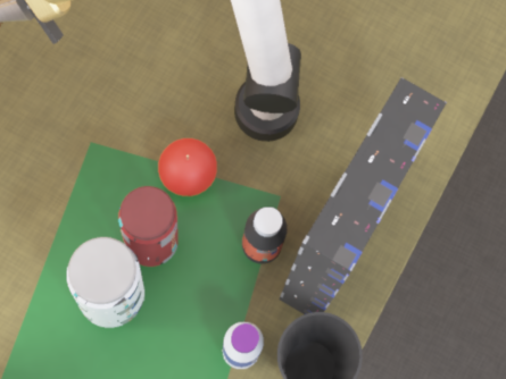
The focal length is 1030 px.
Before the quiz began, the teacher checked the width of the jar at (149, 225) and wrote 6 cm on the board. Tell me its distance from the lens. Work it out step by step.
True size = 6.0 cm (given)
Edges: (121, 227), (177, 225)
Size in the image = √((177 − 121)² + (227 − 225)²) = 56 px
Depth = focal length × true size ÷ size in the image = 1030 × 6.0 ÷ 56 = 110.4 cm
